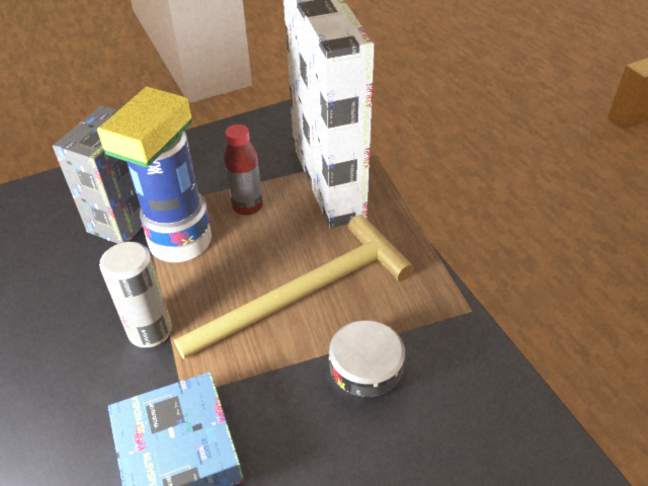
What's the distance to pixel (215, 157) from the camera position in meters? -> roughly 1.024 metres
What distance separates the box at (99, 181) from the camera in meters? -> roughly 0.814 metres
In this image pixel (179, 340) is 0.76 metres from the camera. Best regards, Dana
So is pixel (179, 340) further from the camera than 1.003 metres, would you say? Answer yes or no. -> no
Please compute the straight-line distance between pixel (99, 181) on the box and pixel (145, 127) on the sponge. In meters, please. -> roughly 0.133 metres
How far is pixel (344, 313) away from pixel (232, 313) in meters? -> roughly 0.138 metres
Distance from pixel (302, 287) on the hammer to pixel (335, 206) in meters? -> roughly 0.134 metres
